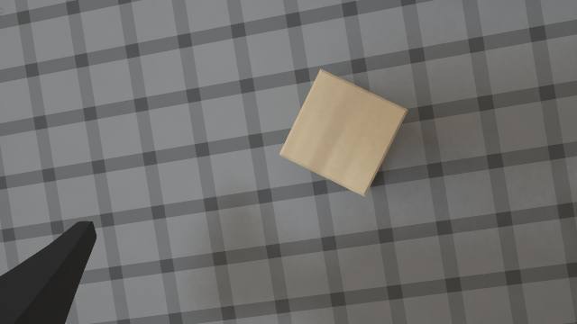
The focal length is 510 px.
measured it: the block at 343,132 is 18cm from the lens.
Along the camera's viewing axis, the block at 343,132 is 18cm out.
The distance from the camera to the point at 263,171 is 21.8cm.
